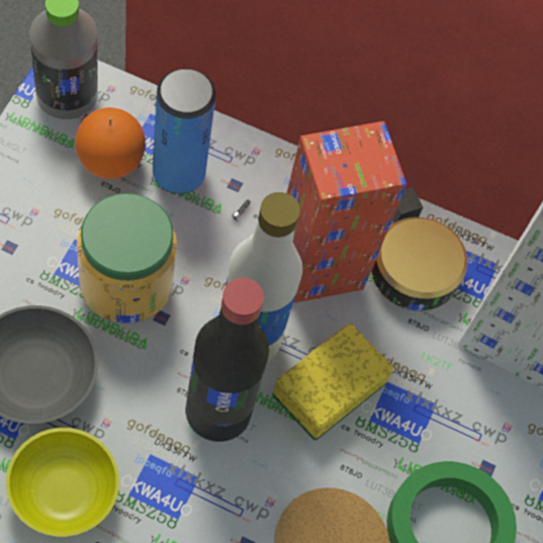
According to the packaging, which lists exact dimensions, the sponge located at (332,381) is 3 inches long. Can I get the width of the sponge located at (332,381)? 2 inches
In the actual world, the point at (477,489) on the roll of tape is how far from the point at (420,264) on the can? 6.7 inches
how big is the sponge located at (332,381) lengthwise You said it's 3 inches.
